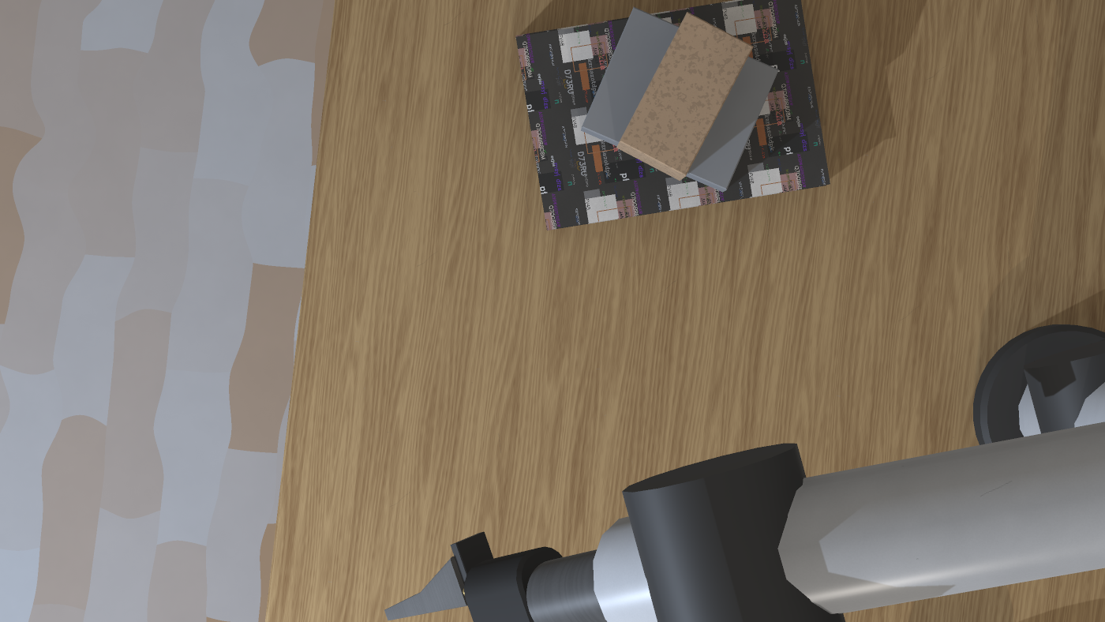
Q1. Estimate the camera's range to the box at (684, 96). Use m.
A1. About 1.5 metres.

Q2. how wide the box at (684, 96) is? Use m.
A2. About 0.05 metres.

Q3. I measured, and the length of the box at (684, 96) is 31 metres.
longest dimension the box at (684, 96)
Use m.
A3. Roughly 0.1 metres. The 31 metres figure must have the wrong number or unit.

